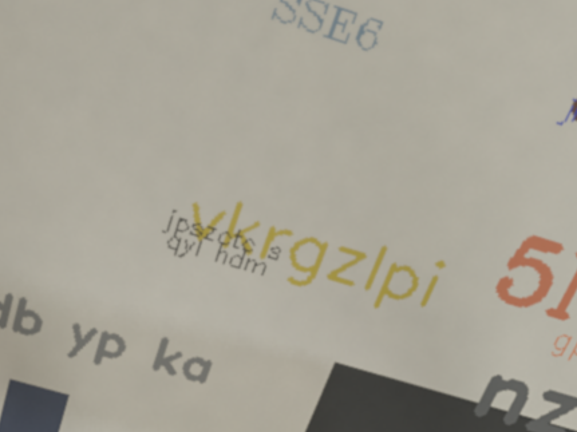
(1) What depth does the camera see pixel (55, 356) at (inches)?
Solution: Pixel (55, 356) sits about 5.3 in away.
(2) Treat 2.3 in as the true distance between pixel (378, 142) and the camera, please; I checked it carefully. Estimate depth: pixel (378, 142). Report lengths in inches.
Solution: 2.3 in from the camera.
